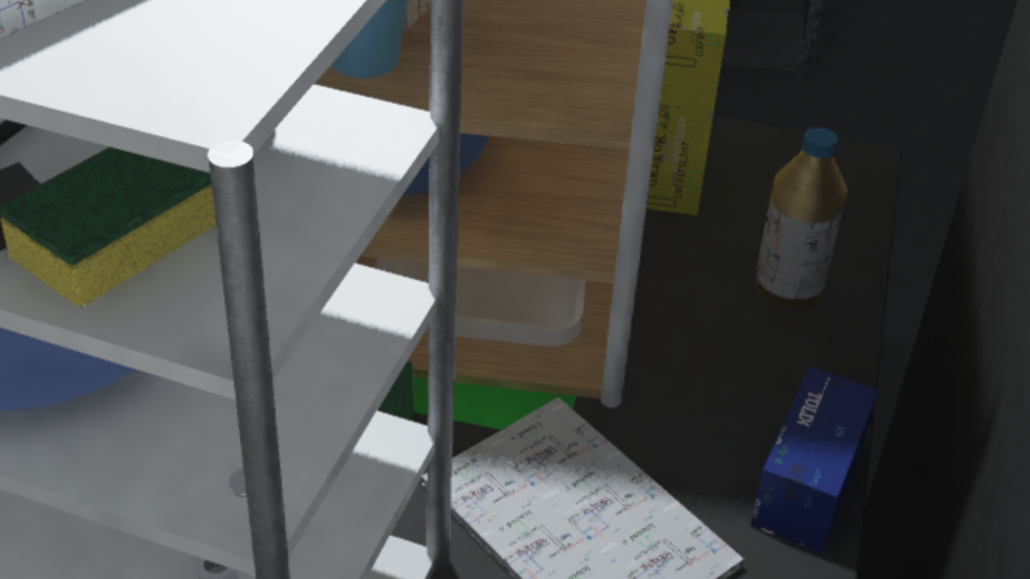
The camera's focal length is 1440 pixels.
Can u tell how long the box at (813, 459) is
The longest visible dimension of the box at (813, 459) is 14.7 cm.

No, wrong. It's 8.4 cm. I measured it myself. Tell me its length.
The span of the box at (813, 459) along its longest direction is 8.4 cm.

